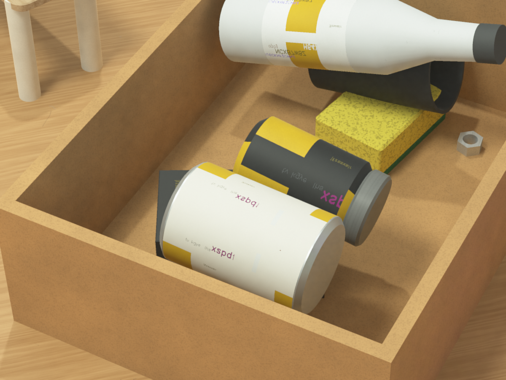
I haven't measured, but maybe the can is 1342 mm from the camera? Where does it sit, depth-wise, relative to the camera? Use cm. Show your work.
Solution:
Physical span ≈ 12.6 cm
Edge pixels: (168, 202), (334, 272)
Span in pixels = √((334 - 168)² + (272 - 202)²) = 180 px
Focal length ≈ 1460 px
Distance from the camera = focal length · physical span / span in pixels = 1460 · 12.6 / 180 = 102.2 cm
